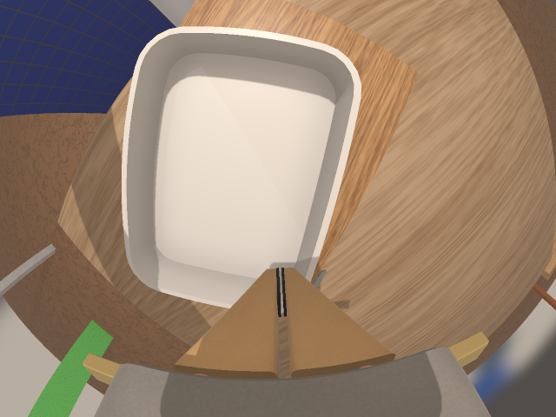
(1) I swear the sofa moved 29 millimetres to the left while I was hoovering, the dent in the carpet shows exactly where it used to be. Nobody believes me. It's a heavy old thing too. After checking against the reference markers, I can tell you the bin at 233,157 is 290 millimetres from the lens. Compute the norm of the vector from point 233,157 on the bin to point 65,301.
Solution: I get 2847 millimetres.
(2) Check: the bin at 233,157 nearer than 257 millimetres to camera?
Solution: Nope.
